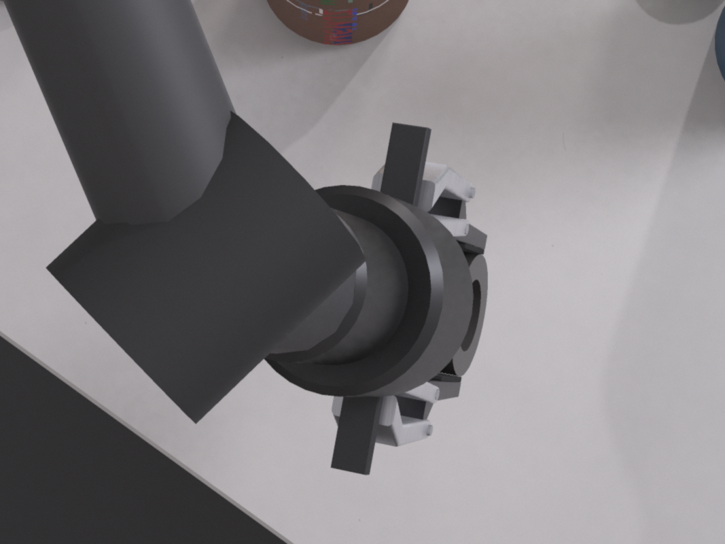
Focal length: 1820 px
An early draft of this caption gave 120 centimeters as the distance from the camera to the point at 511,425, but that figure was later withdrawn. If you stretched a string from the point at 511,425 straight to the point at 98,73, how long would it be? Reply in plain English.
The distance is about 51.3 centimeters.
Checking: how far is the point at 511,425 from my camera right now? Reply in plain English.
About 95.6 centimeters from the camera.
